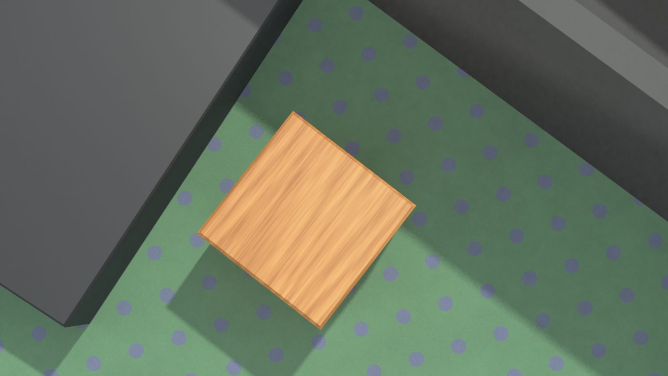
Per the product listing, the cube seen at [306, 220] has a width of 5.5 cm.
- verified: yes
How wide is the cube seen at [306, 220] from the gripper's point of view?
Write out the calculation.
Real span = 5.5 cm, as given
No estimate is needed, so the answer is 5.5 cm.
